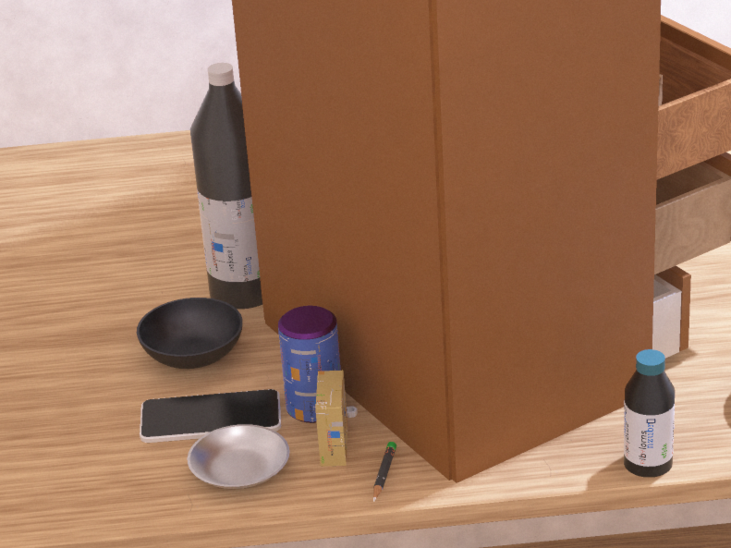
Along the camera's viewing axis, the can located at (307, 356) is 217 cm out.
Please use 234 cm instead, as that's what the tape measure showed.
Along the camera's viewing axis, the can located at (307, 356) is 234 cm out.
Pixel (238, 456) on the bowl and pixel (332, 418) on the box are 14 cm apart.
